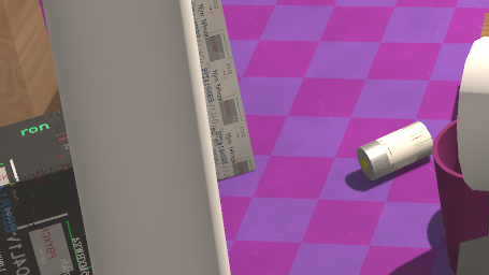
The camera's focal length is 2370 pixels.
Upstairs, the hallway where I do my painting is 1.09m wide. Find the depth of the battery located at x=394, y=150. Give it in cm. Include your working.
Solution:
Actual size ≈ 2.5 cm
Opposite edges: (388, 134), (402, 166)
Size in the image = √((402 - 388)² + (166 - 134)²) = 35 px
Depth = focal length × actual size / size in the image = 2370 × 2.5 / 35 = 169.3 cm
